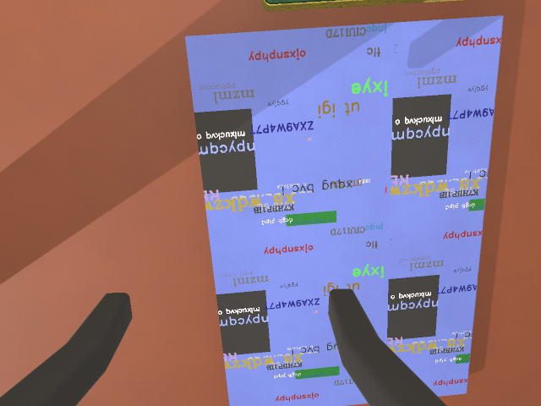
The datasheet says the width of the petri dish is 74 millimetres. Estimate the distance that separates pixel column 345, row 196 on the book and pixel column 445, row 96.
roughly 72 millimetres
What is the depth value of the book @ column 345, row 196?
216 millimetres or so.
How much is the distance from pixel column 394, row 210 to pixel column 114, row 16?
My estimate is 175 millimetres.
